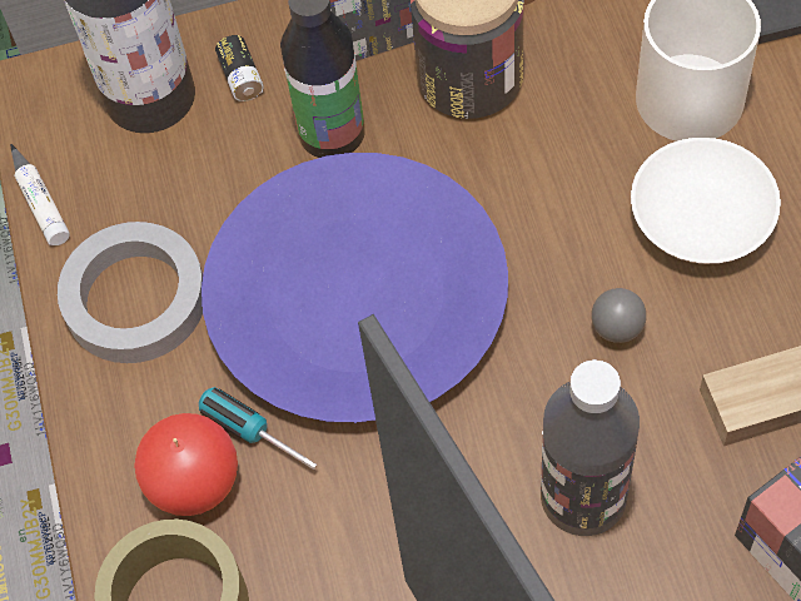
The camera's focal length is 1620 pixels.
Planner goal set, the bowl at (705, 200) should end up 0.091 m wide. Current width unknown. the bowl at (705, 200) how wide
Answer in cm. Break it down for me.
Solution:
Depth ≈ 123.7 cm
Edges: (632, 200), (779, 200)
Apparent size = 779 − 632 = 147 px
Real size = depth × apparent size / focal length = 123.7 × 147 / 1620 = 11.2 cm
